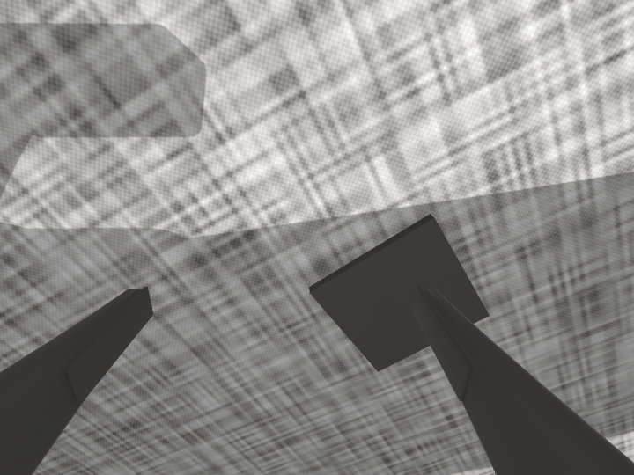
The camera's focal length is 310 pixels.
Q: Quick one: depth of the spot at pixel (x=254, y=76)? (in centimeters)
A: roughly 13.1 cm
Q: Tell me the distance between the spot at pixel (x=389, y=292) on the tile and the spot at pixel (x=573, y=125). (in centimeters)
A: roughly 11.8 cm
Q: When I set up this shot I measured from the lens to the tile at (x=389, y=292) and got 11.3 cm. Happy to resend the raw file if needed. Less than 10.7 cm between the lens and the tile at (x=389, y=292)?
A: no
